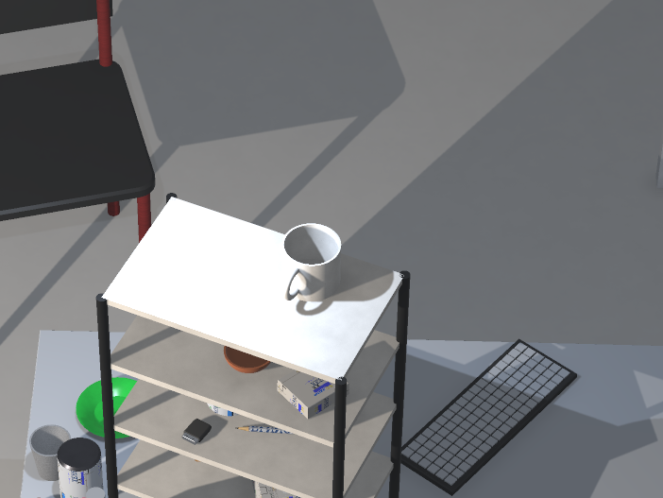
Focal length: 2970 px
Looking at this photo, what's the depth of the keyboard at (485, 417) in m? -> 5.19 metres.
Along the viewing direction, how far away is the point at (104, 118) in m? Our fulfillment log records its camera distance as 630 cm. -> 6.3 metres.
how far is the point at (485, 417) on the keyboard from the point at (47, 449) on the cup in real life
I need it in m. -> 0.76 metres.
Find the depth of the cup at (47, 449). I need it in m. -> 5.09 metres.
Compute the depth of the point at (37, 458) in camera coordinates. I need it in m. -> 5.03 metres.
